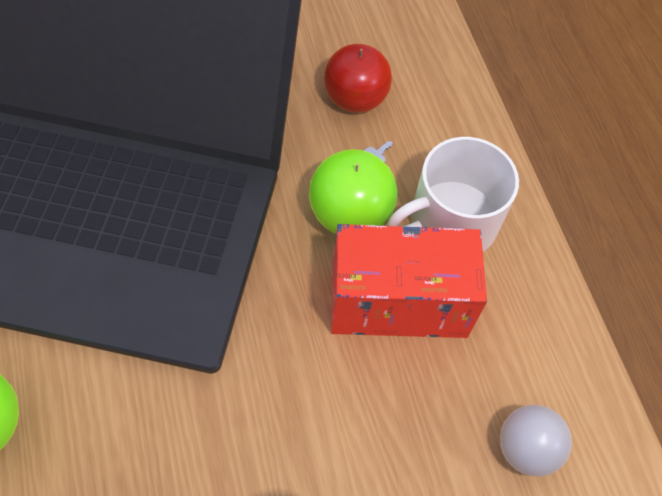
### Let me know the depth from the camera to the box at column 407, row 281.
approx. 649 mm

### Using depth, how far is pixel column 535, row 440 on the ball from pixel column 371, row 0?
approx. 530 mm

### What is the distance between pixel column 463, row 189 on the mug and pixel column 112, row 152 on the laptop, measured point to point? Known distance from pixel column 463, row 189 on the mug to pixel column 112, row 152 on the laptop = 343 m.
About 343 mm, going by the photo. Is 343 m a typo?

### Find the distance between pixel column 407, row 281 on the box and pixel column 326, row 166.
approx. 137 mm

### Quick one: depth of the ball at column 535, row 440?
approx. 617 mm

